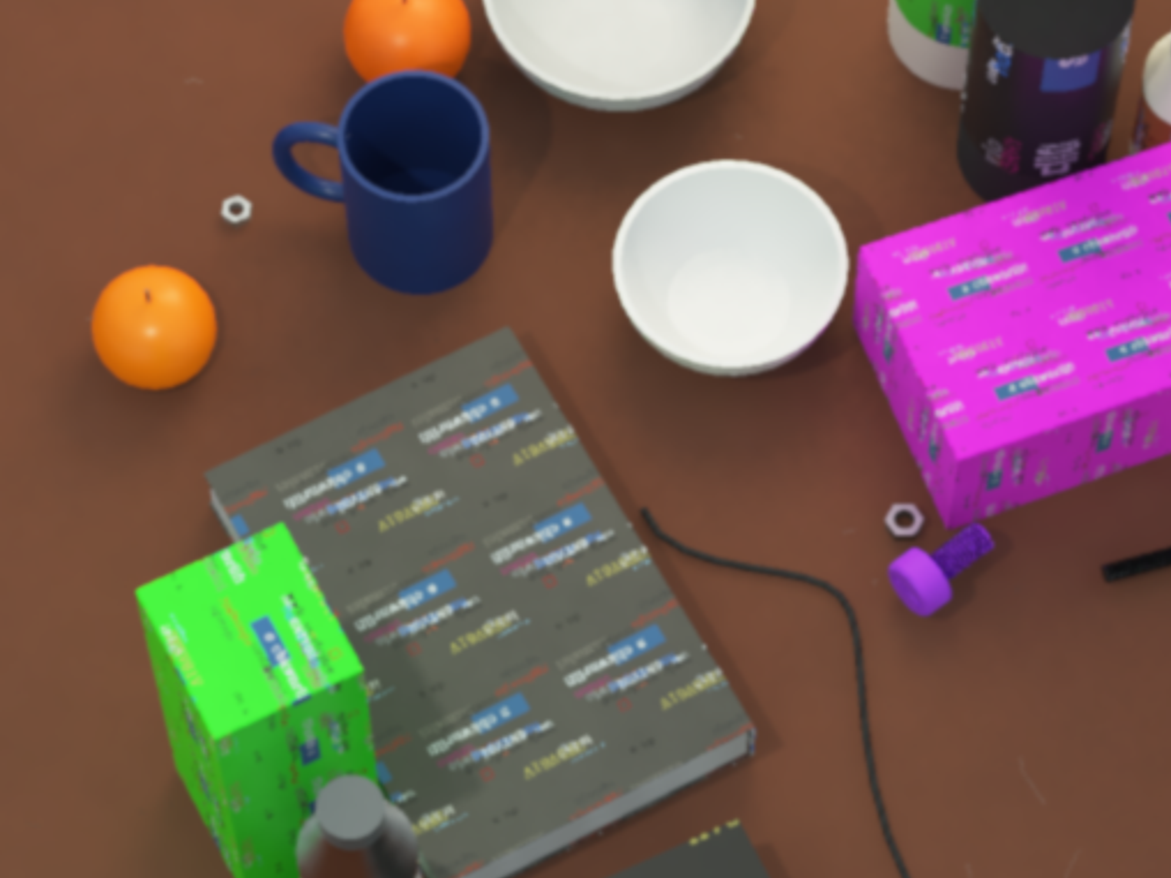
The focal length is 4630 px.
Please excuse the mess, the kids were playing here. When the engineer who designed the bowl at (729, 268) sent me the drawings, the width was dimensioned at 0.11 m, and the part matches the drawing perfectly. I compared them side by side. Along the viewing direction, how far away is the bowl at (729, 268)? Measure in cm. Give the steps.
Physical size ≈ 11.0 cm (given)
Edges: (653, 188), (808, 343)
Apparent size = √((808 - 653)² + (343 - 188)²) = 219 px
Depth = focal length · physical size / apparent size = 4630 · 11.0 / 219 = 232.6 cm
